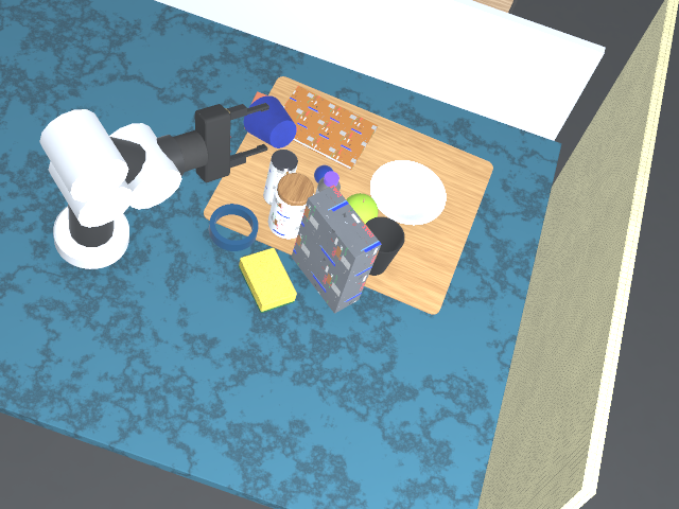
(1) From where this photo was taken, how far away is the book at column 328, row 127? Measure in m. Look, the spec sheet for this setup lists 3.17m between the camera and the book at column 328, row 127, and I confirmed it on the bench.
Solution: 3.17
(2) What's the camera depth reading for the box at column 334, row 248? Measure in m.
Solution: 2.7
